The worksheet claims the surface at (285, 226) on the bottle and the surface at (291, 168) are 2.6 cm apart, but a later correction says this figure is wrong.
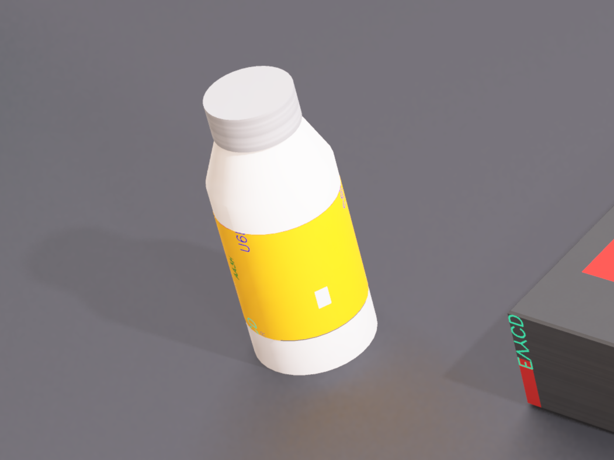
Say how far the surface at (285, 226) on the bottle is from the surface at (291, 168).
1.9 cm
